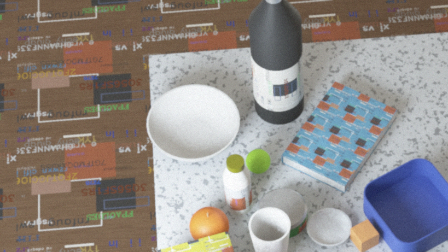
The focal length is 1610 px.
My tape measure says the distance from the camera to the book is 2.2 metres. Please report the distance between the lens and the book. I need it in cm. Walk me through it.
Distance from the camera = 220.0 cm (from the question)
No estimate is needed, so the answer is 220.0 cm.
